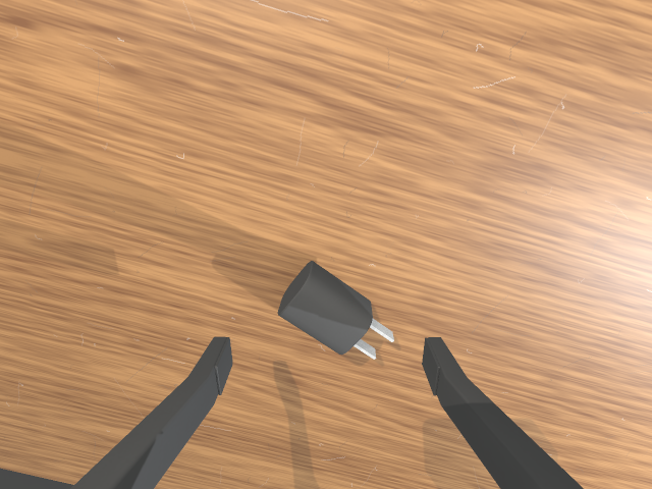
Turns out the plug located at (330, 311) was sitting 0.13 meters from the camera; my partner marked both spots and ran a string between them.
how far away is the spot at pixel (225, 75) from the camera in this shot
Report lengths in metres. 0.121
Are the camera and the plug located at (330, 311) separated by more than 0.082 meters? Yes
